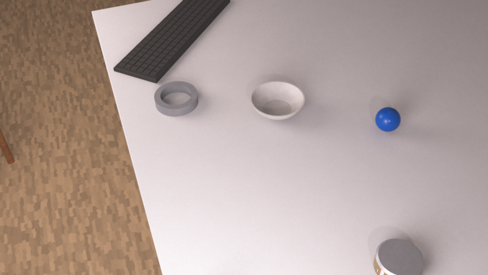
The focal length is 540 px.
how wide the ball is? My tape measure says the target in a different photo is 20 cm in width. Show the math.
Depth ≈ 120.9 cm
Edges: (379, 128), (396, 110)
Size in the image = √((396 - 379)² + (128 - 110)²) = 25 px
Real size = depth · size in the image / focal length = 120.9 · 25 / 540 = 5.6 cm
